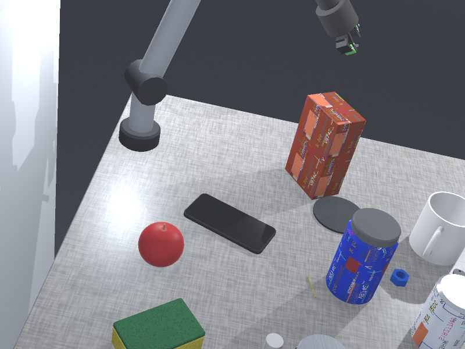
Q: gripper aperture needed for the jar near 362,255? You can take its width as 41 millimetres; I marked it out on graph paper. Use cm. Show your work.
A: True size ≈ 4.1 cm, as given
Answer: 4.1 cm
